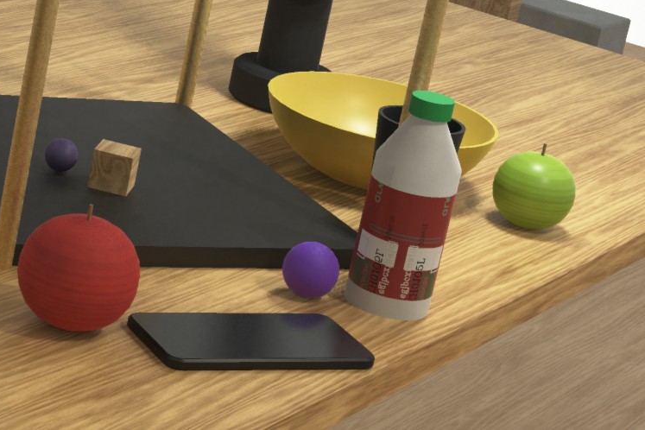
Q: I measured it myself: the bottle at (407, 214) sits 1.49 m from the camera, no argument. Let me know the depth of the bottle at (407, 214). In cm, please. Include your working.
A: Distance from the camera: about 149.0 cm (from the question)
Answer: 149.0 cm
